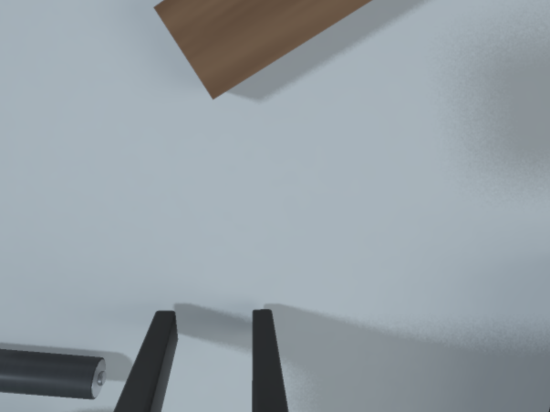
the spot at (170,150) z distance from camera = 9.2 centimetres
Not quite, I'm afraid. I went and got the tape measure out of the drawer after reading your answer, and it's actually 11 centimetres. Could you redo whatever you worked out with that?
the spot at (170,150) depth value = 11 centimetres
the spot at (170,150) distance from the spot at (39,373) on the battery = 8 centimetres
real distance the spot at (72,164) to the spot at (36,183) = 1.2 centimetres
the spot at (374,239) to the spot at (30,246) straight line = 9.9 centimetres
